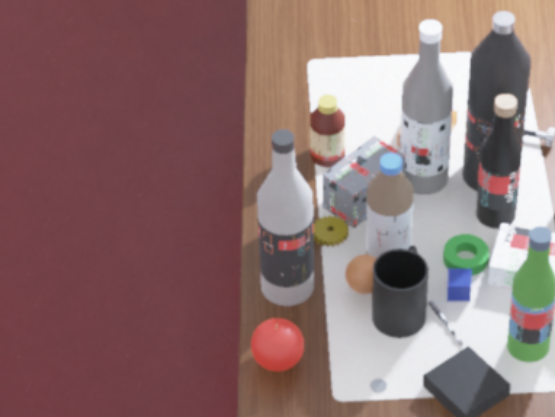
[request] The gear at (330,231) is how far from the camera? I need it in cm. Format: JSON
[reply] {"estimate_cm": 280}
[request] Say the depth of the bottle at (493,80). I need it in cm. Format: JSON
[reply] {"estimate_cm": 269}
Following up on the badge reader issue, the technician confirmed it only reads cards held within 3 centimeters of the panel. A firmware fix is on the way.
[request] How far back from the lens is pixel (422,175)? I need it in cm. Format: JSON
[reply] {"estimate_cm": 283}
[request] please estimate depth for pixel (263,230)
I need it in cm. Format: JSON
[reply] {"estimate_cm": 263}
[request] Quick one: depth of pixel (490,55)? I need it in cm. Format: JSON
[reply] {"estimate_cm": 268}
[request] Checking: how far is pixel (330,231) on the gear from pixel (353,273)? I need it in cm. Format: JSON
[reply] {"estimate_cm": 12}
